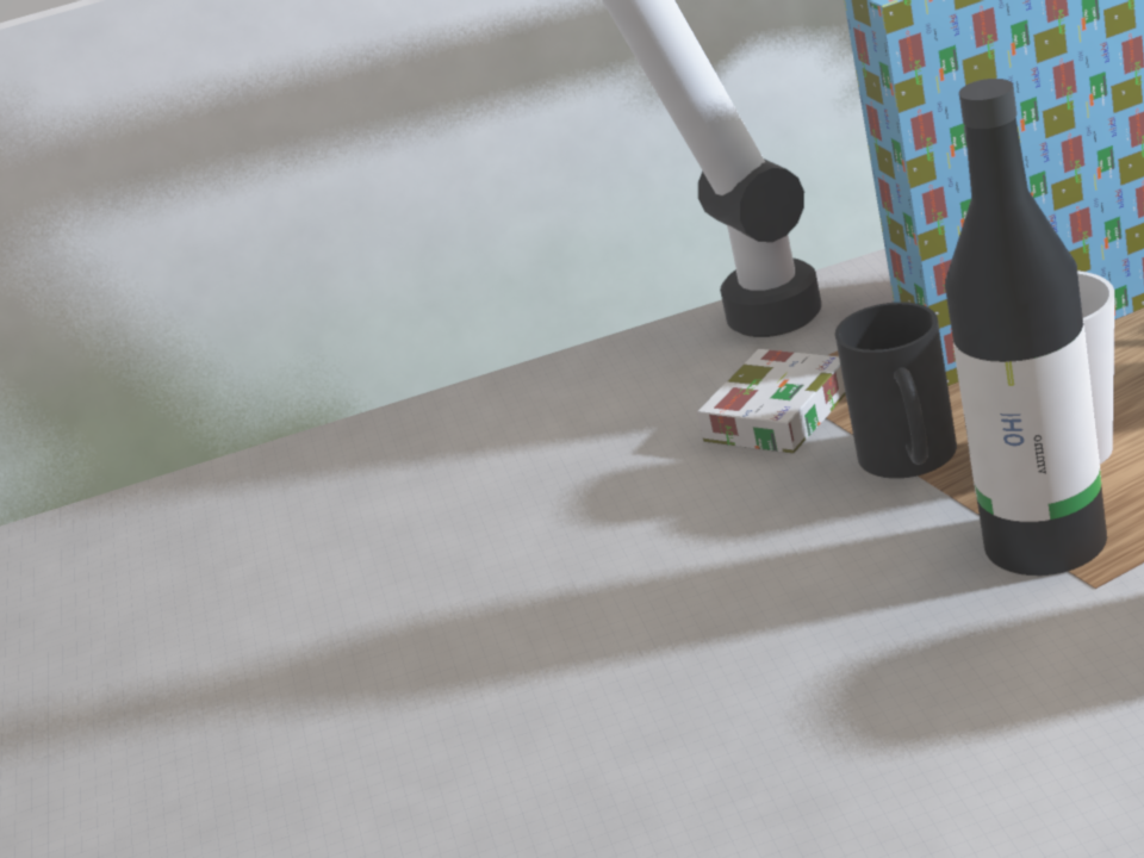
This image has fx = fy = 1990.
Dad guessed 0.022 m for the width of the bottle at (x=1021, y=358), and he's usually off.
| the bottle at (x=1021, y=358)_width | 0.073 m |
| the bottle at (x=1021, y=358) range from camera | 1.133 m |
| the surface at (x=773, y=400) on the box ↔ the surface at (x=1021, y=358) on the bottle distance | 0.303 m |
